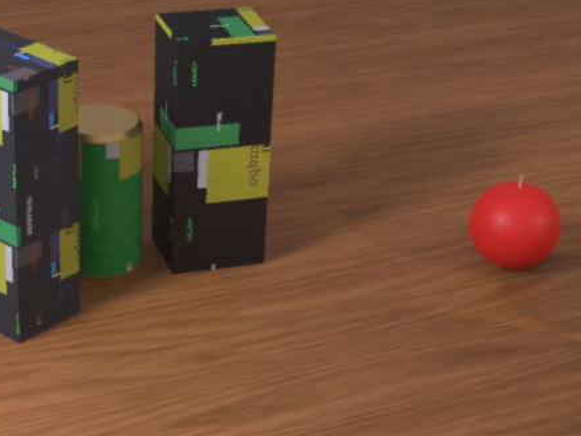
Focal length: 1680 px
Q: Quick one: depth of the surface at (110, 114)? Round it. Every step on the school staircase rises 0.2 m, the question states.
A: Approx. 1.3 m
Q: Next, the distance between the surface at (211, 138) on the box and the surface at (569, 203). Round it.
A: Approx. 0.4 m
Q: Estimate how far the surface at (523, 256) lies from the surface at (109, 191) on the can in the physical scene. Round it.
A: Approx. 0.3 m
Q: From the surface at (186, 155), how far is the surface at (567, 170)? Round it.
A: Approx. 0.4 m
